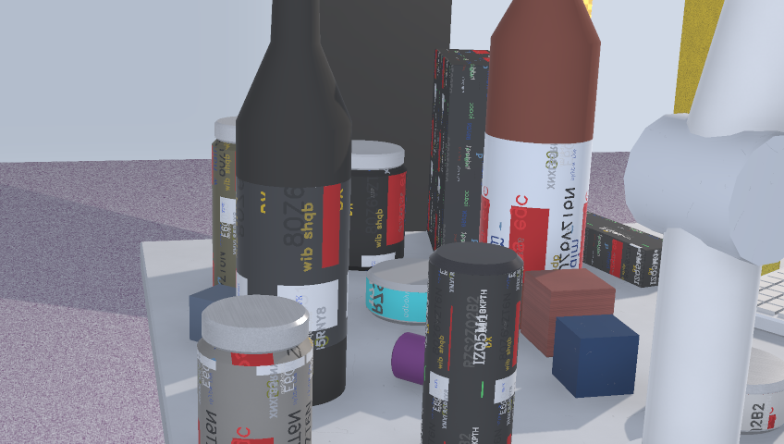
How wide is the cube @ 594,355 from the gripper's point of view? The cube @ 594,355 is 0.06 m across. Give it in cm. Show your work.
Physical size ~ 6.0 cm (given)
Answer: 6.0 cm
